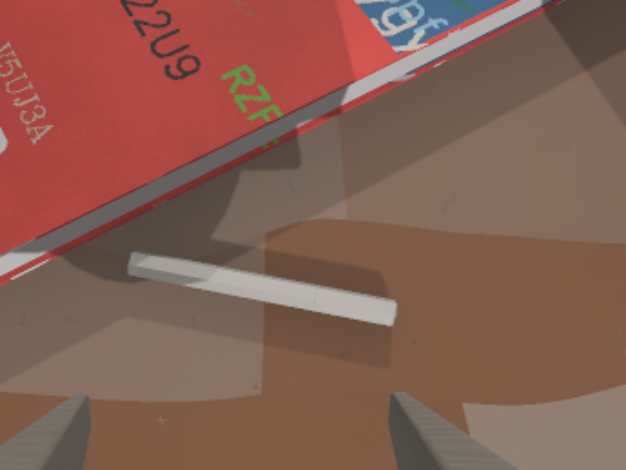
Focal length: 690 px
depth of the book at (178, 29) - 158 mm
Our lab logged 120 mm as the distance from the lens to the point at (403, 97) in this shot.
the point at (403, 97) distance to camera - 120 mm
